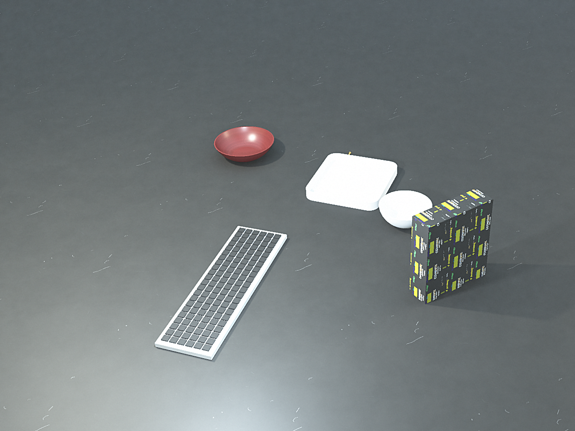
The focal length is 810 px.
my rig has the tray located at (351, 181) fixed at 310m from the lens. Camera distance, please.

That 310m doesn't fit this picture. I'd estimate 2.17m.

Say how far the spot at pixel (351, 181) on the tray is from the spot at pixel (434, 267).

~0.52m.

